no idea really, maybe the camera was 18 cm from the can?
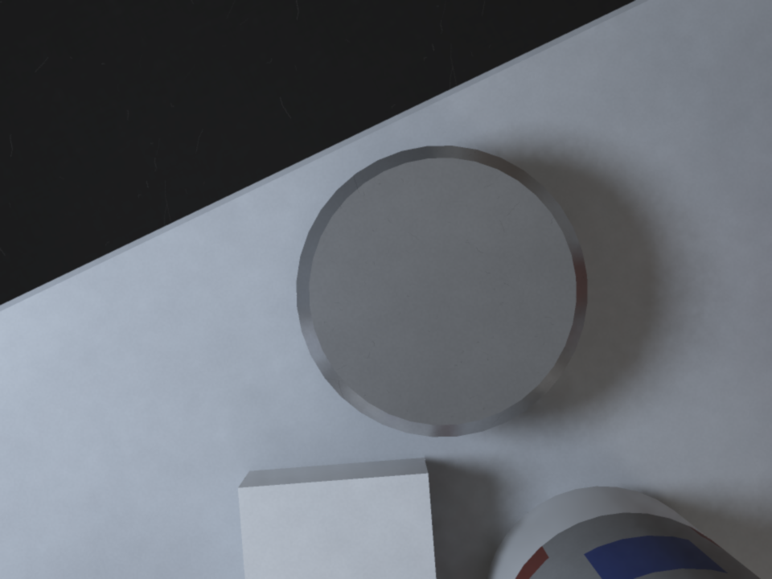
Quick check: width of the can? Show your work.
Depth ≈ 32.0 cm
Opposite edges: (297, 291), (587, 291)
Span in pixels = 587 − 297 = 290 px
Focal length ≈ 1110 px
Actual span = depth × span in pixels / focal length = 32.0 × 290 / 1110 = 8.4 cm
